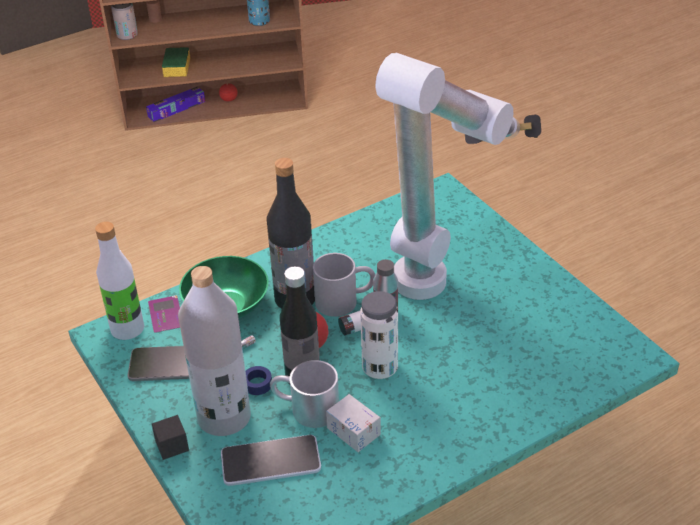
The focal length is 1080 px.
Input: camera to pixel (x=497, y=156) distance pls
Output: ~3.34 meters
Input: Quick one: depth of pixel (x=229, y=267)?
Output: ~2 meters
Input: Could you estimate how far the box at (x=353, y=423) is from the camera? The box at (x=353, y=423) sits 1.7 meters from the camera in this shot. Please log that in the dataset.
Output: 1.7 meters
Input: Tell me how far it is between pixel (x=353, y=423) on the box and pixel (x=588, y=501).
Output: ~0.88 meters
